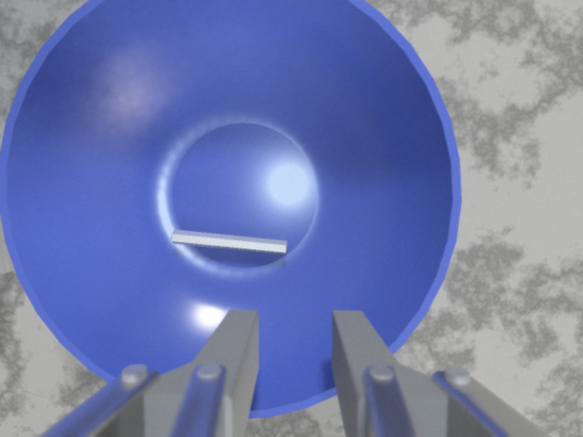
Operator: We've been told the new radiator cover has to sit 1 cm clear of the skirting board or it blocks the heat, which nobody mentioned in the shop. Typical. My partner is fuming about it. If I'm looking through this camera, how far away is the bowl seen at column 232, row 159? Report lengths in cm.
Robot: 16.2 centimeters
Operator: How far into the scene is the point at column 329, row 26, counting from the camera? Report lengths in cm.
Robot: 12.9 centimeters
